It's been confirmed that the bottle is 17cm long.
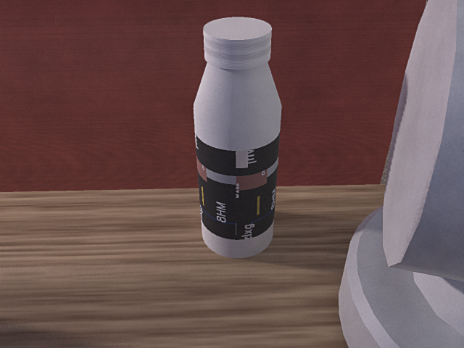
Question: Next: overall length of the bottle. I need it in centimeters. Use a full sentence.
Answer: The overall length of the bottle works out to 17cm.

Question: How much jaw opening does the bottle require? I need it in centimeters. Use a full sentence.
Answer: The bottle has a width of 5cm.

